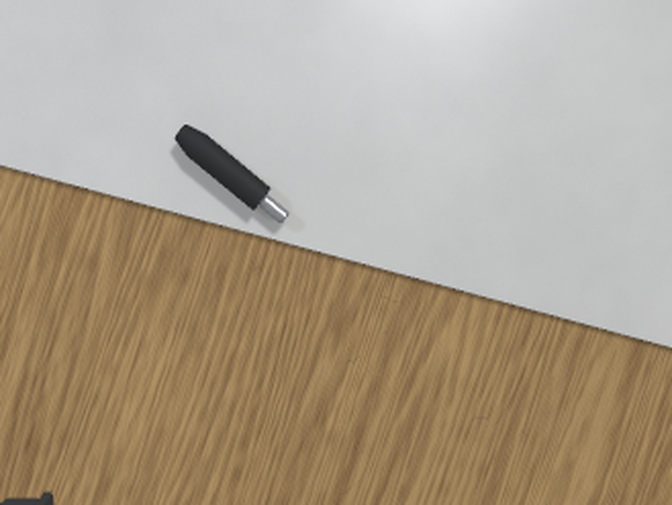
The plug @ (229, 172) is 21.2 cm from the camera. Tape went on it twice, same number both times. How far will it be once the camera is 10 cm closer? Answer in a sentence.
That comes to 11.2 cm.
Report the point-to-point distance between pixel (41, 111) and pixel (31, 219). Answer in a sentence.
It comes to 3.5 cm.
